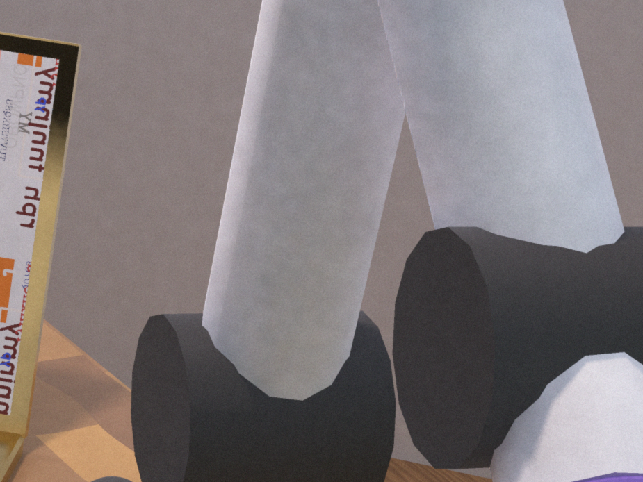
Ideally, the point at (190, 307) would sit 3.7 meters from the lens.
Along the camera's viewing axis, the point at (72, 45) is 1.109 meters out.
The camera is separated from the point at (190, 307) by 3.3 meters.
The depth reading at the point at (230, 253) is 0.835 meters.
